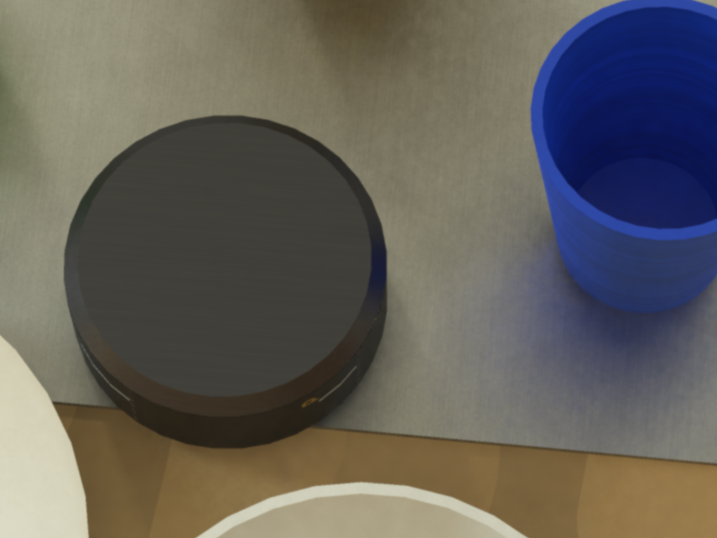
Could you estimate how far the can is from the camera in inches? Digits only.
34.8
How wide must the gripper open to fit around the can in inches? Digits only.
3.3
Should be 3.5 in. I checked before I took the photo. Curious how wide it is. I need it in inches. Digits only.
3.5
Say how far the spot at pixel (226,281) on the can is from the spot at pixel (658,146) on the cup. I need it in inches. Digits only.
5.3
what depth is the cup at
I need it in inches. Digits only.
38.5
